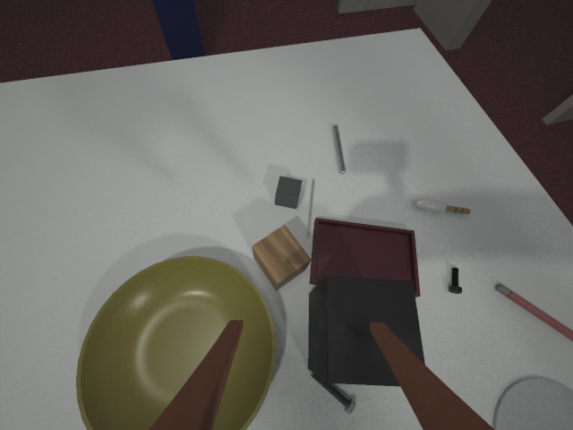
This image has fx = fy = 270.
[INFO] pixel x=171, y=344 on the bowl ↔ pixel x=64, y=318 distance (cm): 9.9
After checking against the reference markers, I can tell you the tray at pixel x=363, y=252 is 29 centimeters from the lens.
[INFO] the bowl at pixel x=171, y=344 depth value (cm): 24.1
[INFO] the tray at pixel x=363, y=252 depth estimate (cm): 29
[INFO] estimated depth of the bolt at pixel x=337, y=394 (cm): 23
